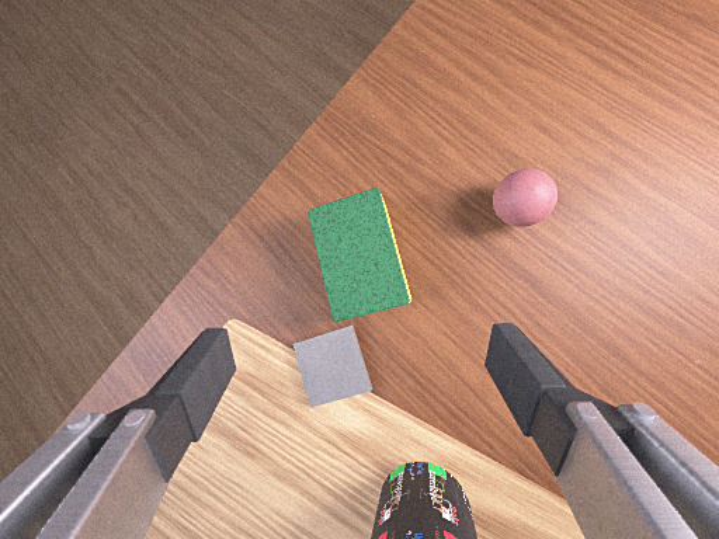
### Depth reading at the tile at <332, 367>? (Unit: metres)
approx. 0.239 meters

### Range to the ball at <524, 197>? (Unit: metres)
approx. 0.191 meters

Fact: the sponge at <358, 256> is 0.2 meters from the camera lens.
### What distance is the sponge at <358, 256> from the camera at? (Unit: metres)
0.2 meters

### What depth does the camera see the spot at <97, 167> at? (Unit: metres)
approx. 1.301 meters

